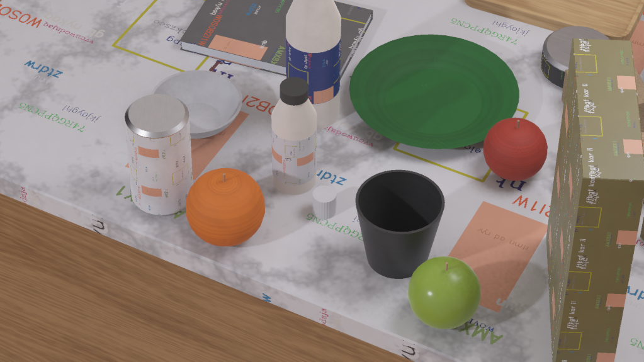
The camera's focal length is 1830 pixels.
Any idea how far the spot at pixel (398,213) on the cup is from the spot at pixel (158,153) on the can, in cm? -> 26 cm
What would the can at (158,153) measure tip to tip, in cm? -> 13 cm
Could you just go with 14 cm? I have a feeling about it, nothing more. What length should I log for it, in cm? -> 13 cm
